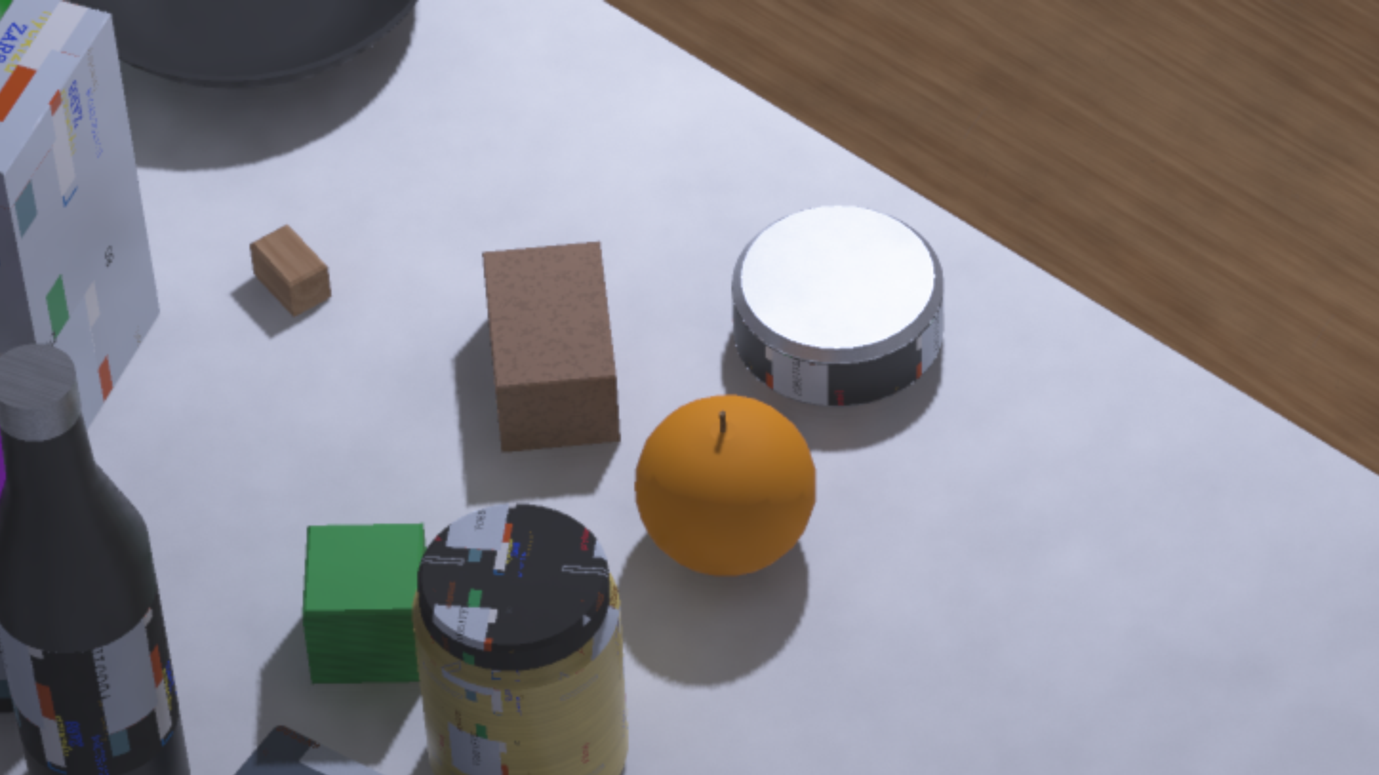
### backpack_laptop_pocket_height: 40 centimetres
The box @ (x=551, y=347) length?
8 centimetres

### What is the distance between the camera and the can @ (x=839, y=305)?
210 centimetres

